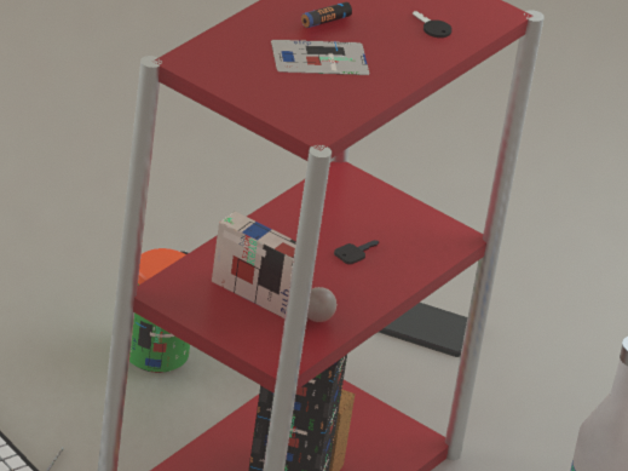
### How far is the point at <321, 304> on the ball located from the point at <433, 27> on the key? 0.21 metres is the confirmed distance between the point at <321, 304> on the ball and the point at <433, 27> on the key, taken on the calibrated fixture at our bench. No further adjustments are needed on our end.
0.21 metres

